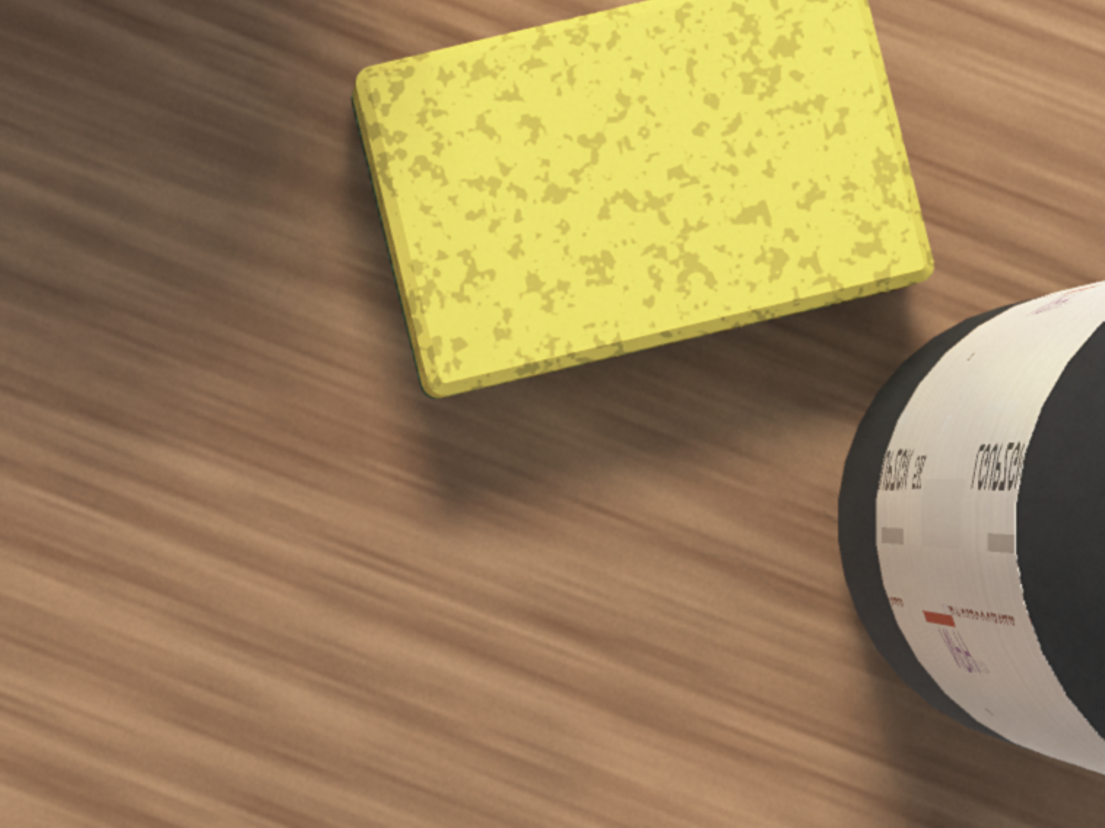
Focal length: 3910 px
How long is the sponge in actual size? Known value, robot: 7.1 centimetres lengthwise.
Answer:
7.1 centimetres
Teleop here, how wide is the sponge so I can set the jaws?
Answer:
4.6 centimetres
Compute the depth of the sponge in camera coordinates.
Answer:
52.9 centimetres
